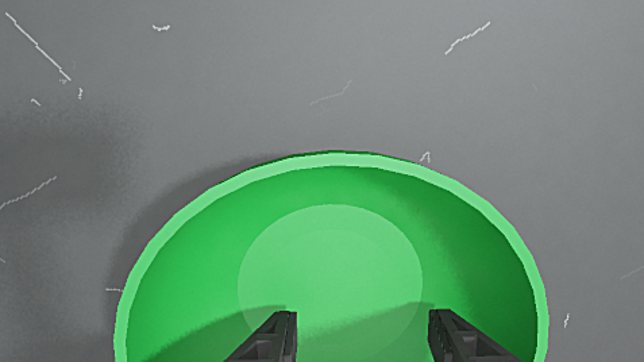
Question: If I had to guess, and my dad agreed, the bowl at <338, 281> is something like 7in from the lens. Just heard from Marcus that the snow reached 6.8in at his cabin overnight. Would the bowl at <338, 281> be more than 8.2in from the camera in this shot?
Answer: Nope.

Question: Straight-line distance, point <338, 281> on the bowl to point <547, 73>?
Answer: Roughly 3.8in.

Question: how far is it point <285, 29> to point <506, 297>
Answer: Roughly 4.1in.

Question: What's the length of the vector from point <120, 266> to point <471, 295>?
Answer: Roughly 4.6in.

